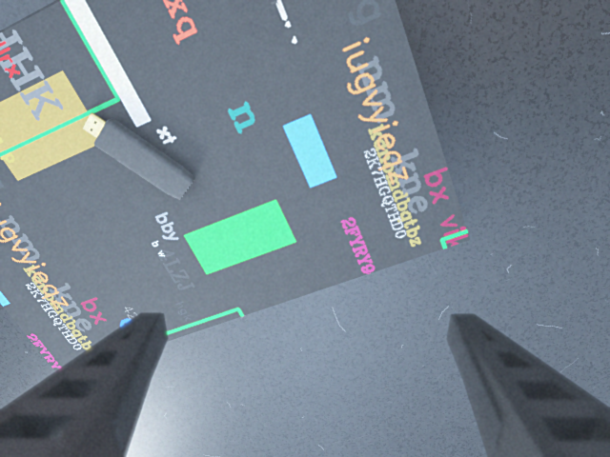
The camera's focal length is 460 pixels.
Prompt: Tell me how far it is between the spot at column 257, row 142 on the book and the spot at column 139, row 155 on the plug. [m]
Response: About 0.048 m.

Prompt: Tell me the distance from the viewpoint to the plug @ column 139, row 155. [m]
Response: Maybe 0.188 m.

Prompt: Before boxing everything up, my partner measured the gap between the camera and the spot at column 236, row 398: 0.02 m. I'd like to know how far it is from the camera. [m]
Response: About 0.266 m, going by the photo. Is 0.02 m a typo?

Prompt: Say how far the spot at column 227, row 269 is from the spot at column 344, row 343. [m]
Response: Somewhere around 0.077 m.

